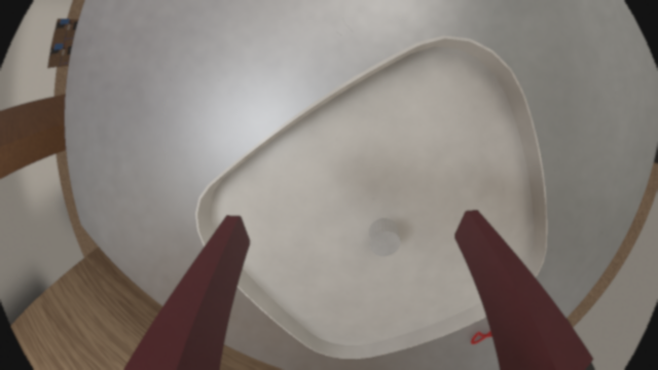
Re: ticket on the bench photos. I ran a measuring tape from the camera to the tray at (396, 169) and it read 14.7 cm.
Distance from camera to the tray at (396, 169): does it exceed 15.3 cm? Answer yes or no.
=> No.
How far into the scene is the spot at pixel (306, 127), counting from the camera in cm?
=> It's 14.6 cm away.
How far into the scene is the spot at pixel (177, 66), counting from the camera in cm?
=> It's 14.1 cm away.
